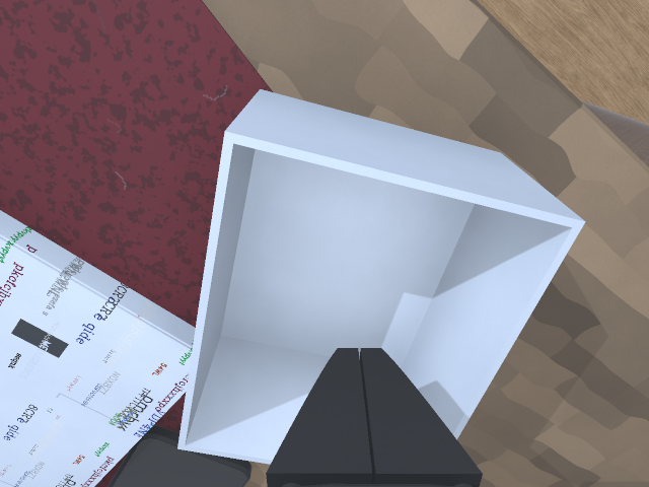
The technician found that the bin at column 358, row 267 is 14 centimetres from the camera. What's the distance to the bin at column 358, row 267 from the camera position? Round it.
14 centimetres

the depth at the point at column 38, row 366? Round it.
15 centimetres

